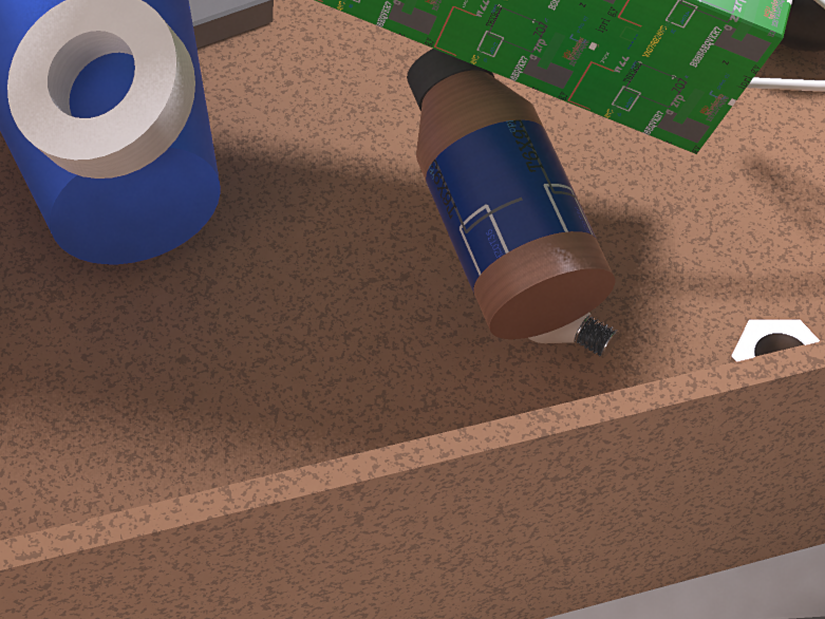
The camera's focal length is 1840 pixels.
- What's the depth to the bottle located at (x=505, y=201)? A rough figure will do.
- 63 cm
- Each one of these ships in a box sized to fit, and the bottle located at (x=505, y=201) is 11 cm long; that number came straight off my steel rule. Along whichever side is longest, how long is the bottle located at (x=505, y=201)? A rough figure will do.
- 11 cm
